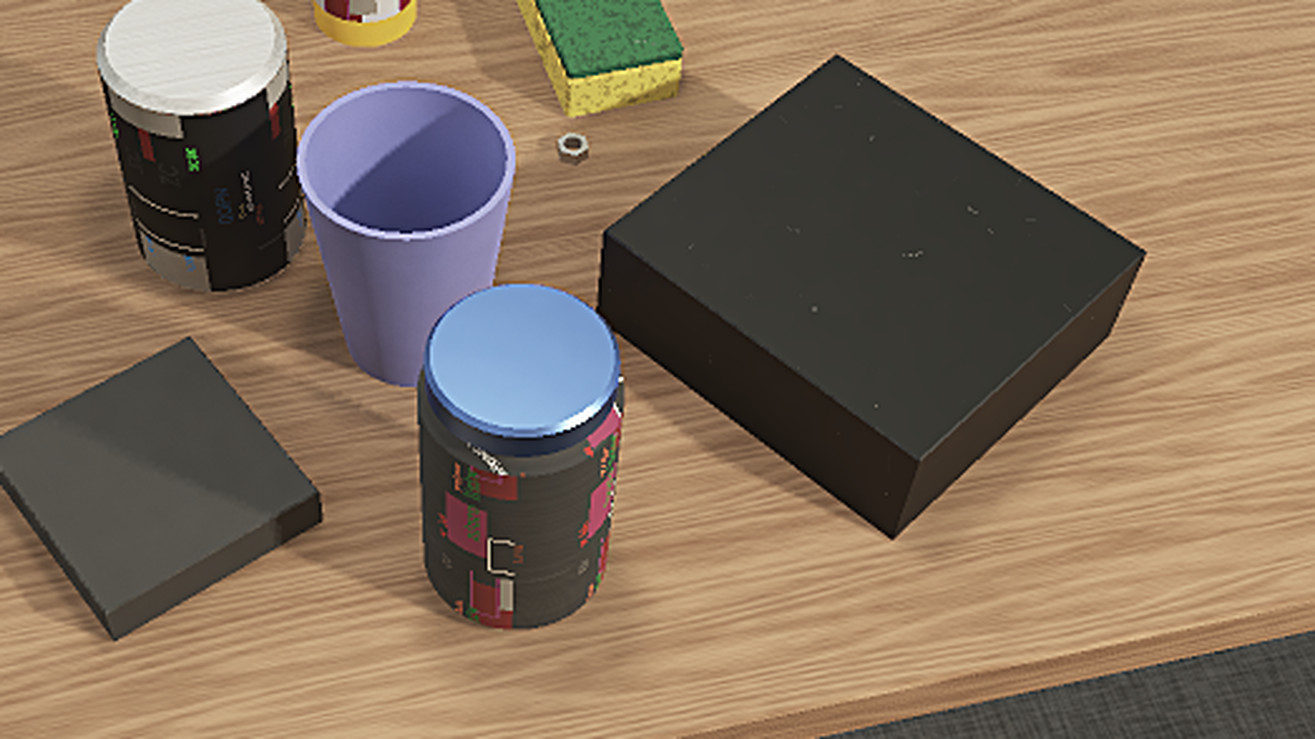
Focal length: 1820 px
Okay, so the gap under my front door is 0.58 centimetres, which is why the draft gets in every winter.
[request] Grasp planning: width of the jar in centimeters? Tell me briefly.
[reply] For the jar, the width is 6.7 centimetres.
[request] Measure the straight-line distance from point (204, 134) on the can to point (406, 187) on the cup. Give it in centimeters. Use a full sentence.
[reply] The direct distance between point (204, 134) on the can and point (406, 187) on the cup works out to 8.7 centimetres.
